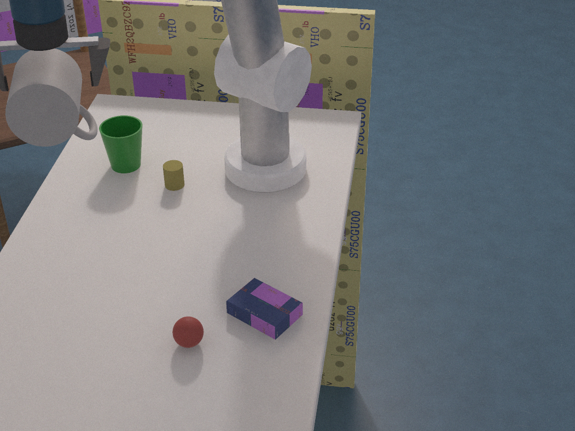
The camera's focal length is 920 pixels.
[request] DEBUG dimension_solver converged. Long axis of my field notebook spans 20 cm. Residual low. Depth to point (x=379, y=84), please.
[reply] 351.9 cm
